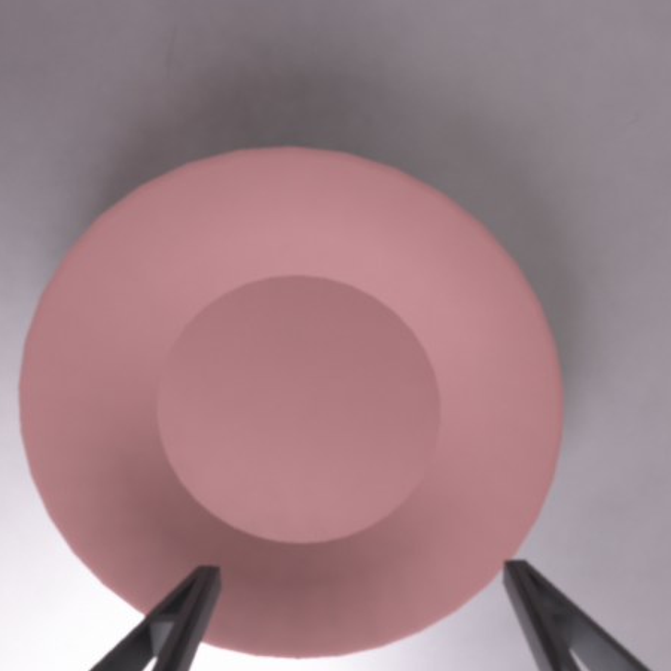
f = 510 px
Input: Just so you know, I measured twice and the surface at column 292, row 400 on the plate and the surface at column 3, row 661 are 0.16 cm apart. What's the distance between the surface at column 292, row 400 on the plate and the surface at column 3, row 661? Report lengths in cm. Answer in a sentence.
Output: About 18.7 cm, going by the photo. Is 0.16 cm a typo?
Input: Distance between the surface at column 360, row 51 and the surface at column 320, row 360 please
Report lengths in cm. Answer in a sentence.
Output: That's roughly 11.4 cm.
